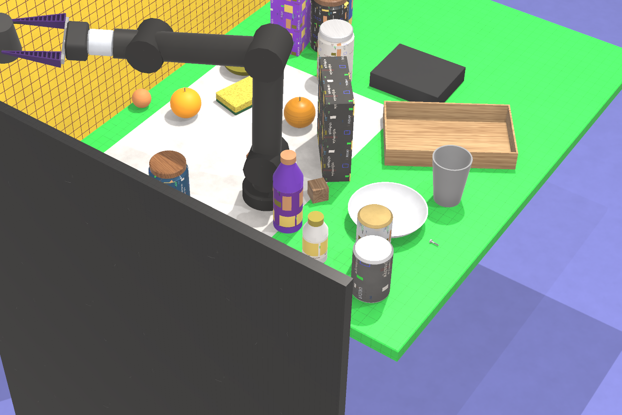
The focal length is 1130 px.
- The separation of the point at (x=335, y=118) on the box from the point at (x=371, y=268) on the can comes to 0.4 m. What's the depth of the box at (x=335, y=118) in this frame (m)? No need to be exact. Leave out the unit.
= 2.5
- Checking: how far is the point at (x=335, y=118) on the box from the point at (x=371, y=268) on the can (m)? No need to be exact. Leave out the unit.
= 0.4
